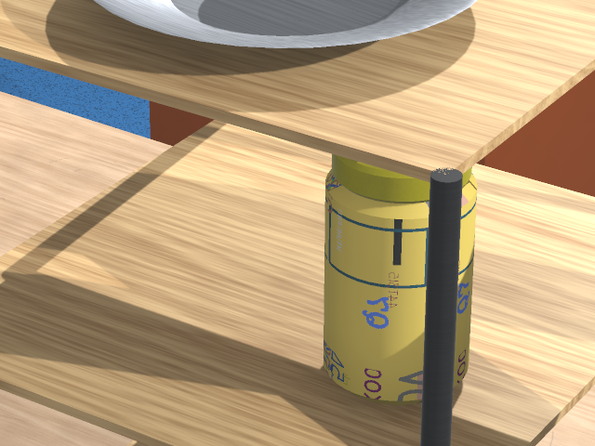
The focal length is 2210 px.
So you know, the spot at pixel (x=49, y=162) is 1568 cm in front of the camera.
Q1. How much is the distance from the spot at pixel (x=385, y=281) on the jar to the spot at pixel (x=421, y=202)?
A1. 39 millimeters.

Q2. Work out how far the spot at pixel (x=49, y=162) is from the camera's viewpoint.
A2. 1568 cm can't be right. It looks like about 1568 millimeters.

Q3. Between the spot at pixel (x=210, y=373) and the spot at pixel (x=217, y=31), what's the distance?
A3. 180 millimeters.

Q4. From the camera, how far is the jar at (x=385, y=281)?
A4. 944 millimeters.

